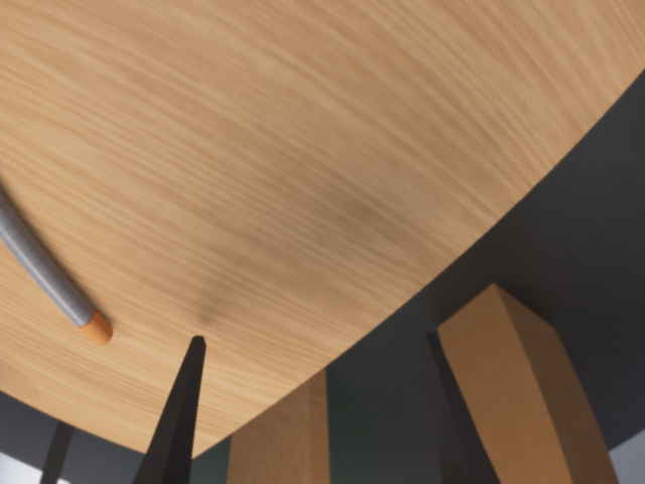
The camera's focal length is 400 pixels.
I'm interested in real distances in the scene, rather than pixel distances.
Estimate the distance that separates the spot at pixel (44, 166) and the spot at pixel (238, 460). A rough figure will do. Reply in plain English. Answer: Straight line: 166 cm.
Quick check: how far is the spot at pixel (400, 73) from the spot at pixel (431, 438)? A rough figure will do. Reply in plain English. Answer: Just about 227 cm.
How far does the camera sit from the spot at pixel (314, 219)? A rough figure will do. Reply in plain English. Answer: Estimated at 11 cm.
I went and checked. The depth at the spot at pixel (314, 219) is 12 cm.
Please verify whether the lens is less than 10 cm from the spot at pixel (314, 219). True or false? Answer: false
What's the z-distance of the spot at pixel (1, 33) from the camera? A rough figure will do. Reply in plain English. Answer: Depth: 7 cm.
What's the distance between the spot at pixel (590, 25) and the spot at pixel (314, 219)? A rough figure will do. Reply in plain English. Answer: It comes to 10 cm.
